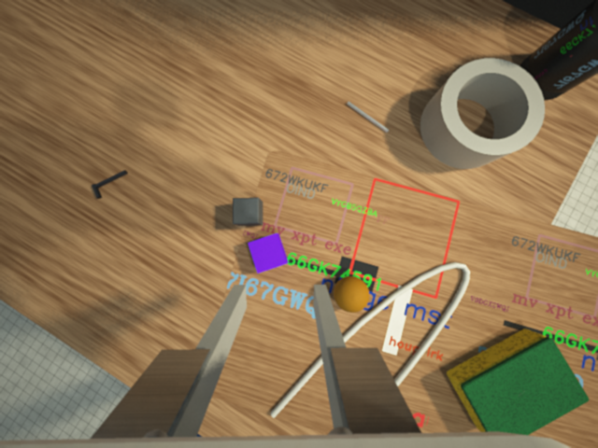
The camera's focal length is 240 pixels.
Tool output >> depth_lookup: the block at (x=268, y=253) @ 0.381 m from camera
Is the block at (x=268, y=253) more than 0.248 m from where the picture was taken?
yes
